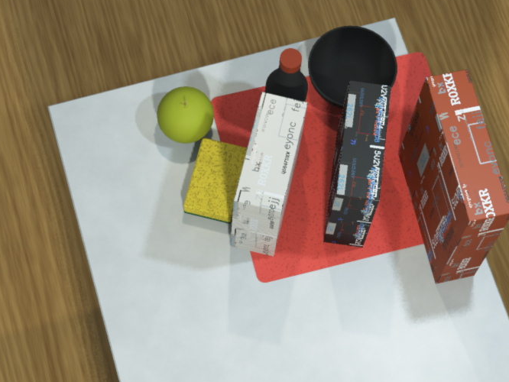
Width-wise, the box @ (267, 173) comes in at 7 cm.
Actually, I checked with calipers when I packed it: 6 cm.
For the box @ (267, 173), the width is 6 cm.
